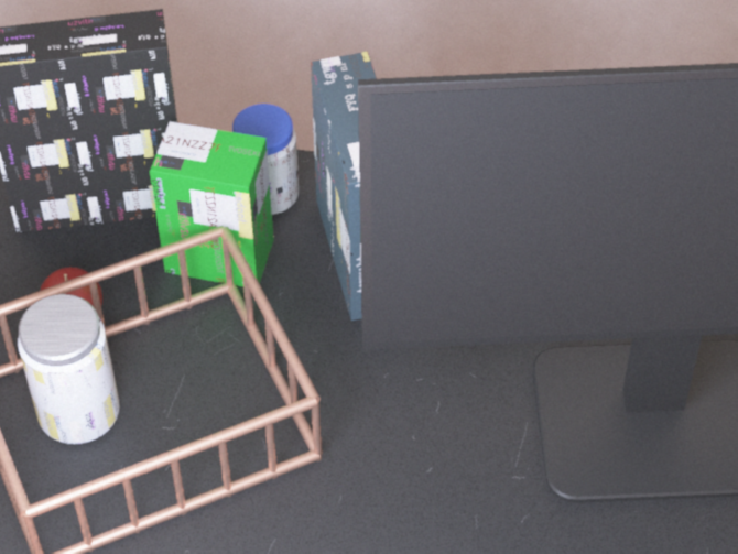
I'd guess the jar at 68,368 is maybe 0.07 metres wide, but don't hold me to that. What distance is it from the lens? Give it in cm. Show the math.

Physical size ≈ 7.7 cm
Edge pixels: (27, 379), (110, 358)
Size in pixels = √((110 - 27)² + (379 - 358)²) = 86 px
Focal length ≈ 1830 px
Distance = focal length × physical size / size in pixels = 1830 × 7.7 / 86 = 163.8 cm
